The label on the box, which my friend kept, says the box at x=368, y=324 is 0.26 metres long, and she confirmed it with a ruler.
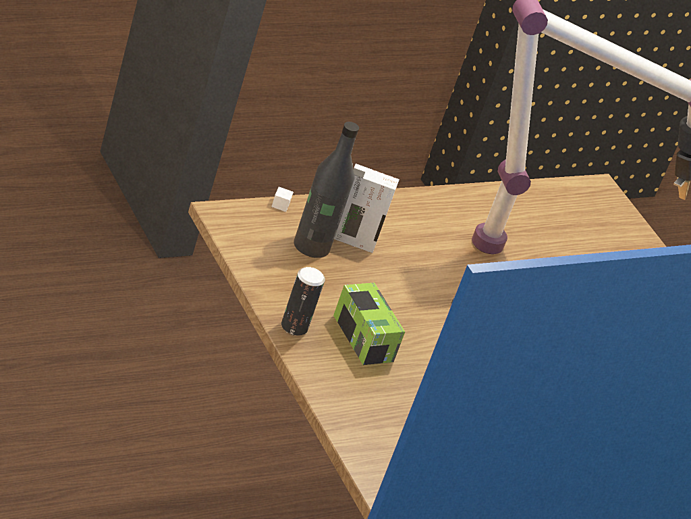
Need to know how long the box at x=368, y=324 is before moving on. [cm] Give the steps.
Actual span = 26.0 cm (your figure)
Answer: 26.0 cm
